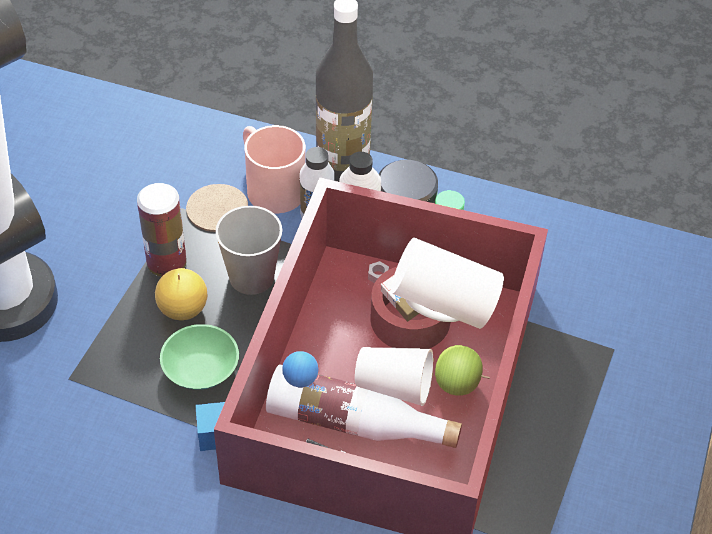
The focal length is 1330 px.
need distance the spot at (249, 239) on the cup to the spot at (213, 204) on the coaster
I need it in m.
0.11 m
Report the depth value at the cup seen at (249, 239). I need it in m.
1.75 m
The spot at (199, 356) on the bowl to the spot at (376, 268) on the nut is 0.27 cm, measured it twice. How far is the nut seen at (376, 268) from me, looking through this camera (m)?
1.77 m
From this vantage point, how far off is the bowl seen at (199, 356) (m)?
1.68 m
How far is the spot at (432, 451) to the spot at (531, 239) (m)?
0.3 m
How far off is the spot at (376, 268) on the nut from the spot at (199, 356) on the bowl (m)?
Roughly 0.27 m. The 0.27 cm figure must have the wrong number or unit.
